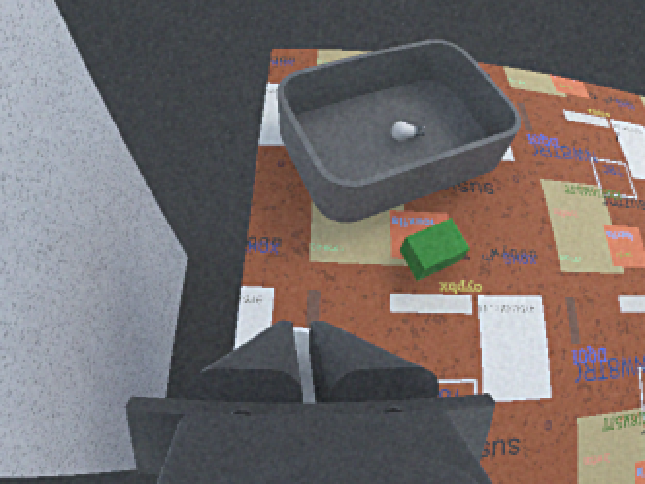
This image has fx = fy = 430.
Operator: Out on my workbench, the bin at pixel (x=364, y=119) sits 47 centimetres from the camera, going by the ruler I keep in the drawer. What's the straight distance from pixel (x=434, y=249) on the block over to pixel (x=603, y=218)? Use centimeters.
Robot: 24
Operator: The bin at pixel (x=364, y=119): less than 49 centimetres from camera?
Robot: yes
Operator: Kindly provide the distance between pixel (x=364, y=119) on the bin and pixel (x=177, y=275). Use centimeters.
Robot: 78
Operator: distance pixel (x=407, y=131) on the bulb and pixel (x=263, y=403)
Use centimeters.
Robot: 40
